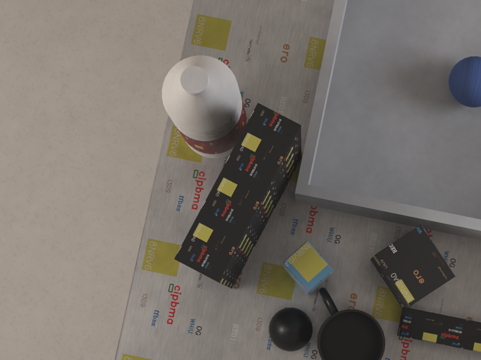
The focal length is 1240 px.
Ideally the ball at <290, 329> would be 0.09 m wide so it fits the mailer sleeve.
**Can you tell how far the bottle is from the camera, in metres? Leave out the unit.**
1.37

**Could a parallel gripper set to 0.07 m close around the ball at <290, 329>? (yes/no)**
Yes

